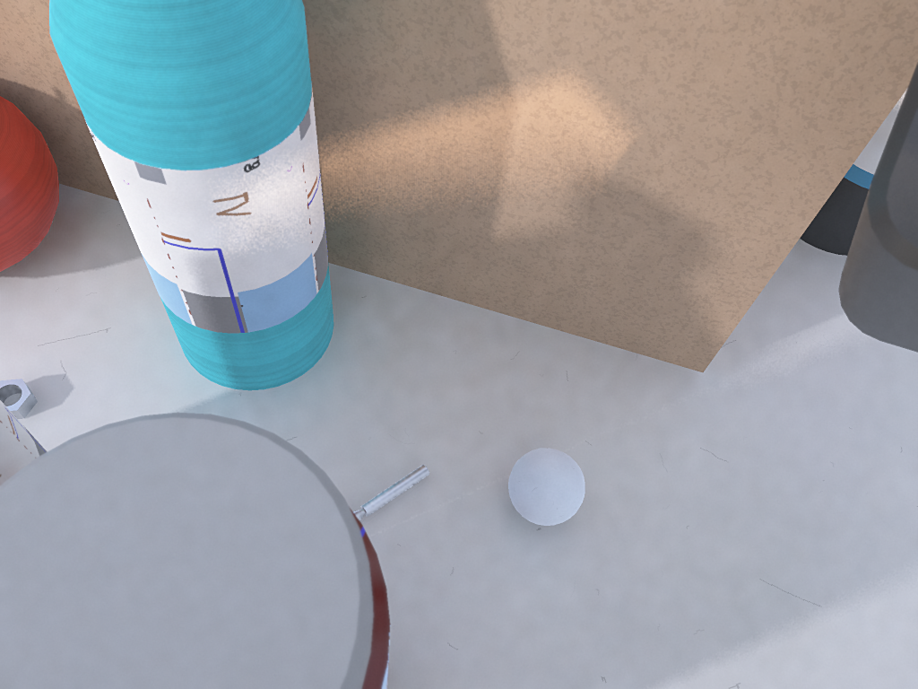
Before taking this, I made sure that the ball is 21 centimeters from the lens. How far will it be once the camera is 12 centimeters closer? 9 centimeters
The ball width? Approx. 2.1 centimeters
